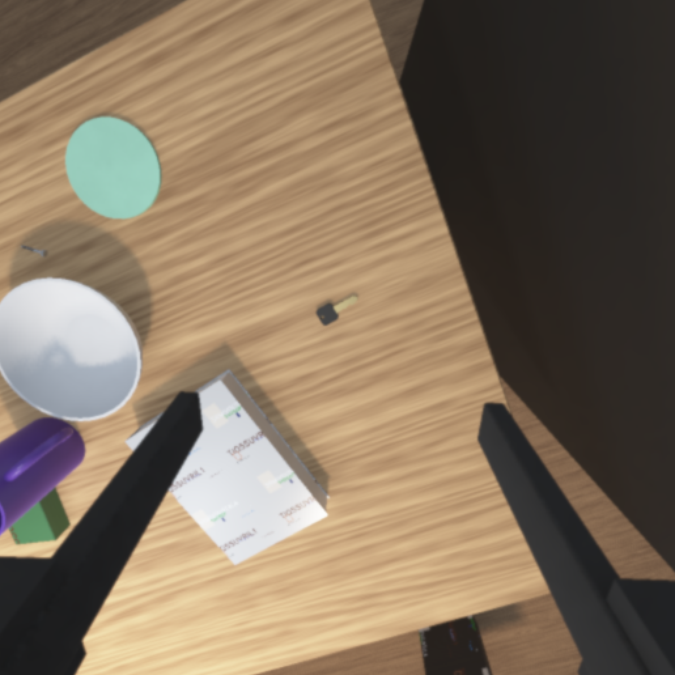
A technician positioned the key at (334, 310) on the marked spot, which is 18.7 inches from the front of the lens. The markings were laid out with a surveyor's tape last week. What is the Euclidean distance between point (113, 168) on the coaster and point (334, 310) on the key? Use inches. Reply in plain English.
It comes to 11.6 inches.

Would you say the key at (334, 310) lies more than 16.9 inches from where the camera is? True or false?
true

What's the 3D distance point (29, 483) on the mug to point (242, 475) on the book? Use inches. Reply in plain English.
I get 9.4 inches.

